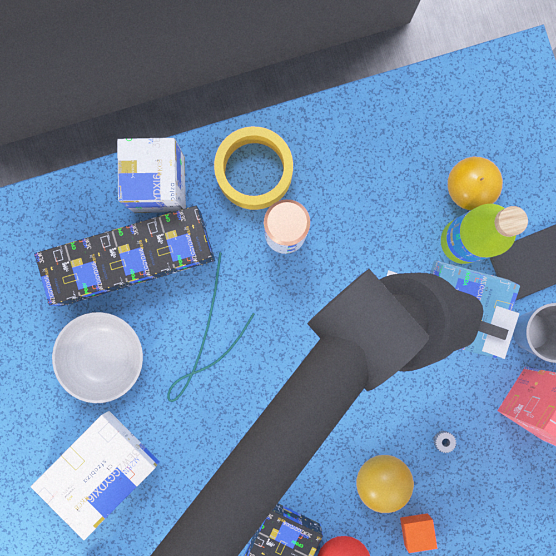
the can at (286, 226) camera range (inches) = 39
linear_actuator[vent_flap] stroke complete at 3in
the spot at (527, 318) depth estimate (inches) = 41
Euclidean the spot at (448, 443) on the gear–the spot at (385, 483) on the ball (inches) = 4
